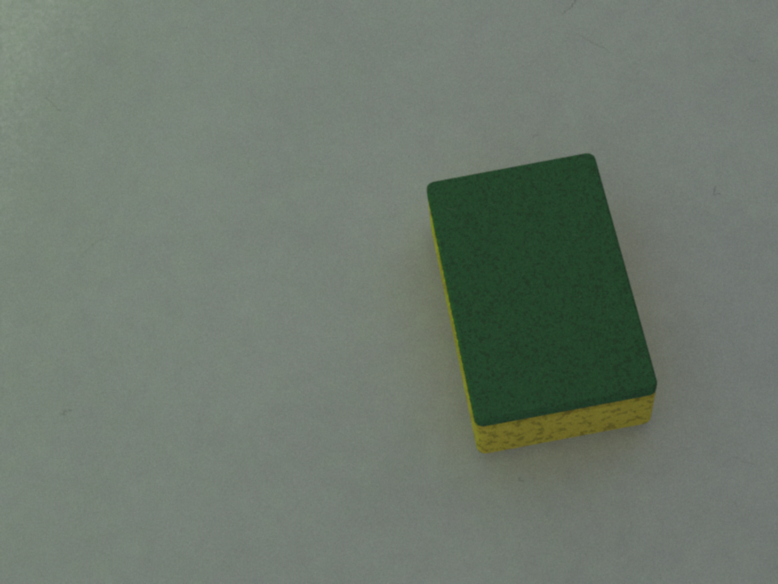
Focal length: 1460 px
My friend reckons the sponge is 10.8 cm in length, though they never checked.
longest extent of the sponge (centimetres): 10.4
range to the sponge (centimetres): 52.4
